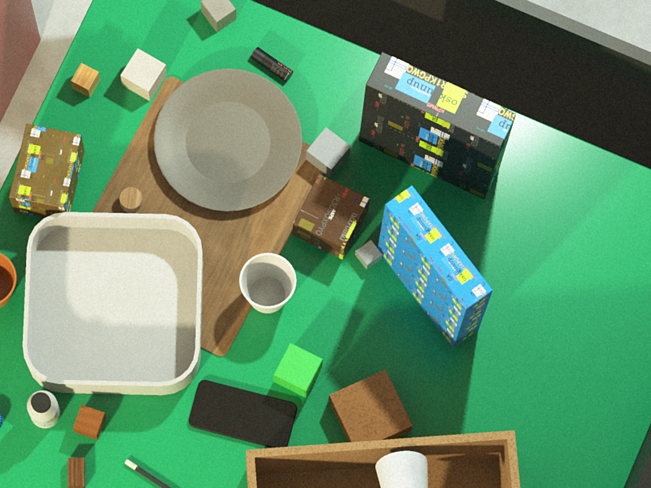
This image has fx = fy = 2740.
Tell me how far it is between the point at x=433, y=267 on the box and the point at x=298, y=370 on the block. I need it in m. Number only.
0.31
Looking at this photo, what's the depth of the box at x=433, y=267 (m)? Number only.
4.02
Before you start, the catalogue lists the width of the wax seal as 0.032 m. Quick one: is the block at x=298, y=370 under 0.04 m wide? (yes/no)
no
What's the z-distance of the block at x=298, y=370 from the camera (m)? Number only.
4.21
